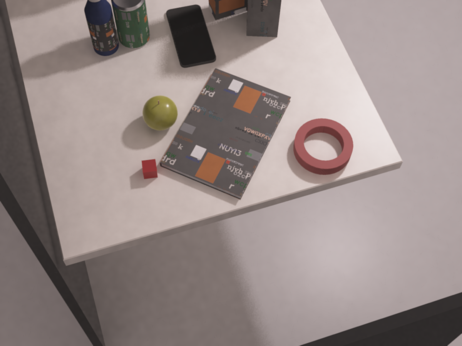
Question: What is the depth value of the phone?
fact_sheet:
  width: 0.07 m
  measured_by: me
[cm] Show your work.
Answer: Physical size ~ 7.0 cm (given)
Edges: (173, 40), (207, 31)
Apparent size = sqrt((207 - 173)**2 + (40 - 31)**2) = 35 px
Focal length ~ 680 px
Distance from the camera = focal length * physical size / apparent size = 680 * 7.0 / 35 = 136.0 cm
